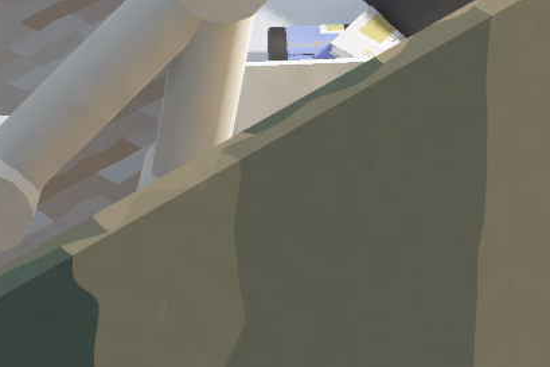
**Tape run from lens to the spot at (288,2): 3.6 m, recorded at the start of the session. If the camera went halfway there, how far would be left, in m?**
1.8 m

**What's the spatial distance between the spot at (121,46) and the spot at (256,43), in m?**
About 0.7 m

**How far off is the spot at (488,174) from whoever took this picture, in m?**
About 2.4 m

